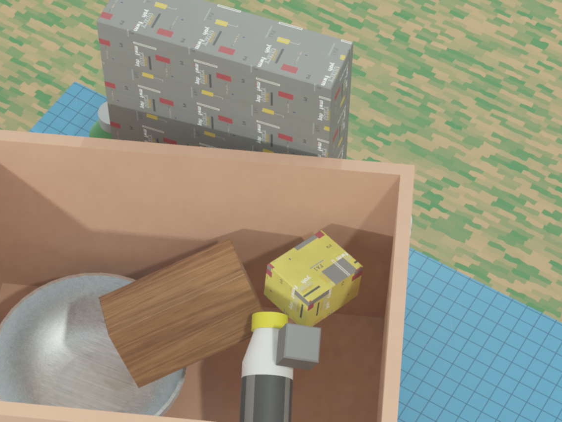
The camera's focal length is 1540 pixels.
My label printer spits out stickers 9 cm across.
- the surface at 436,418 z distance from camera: 136 cm
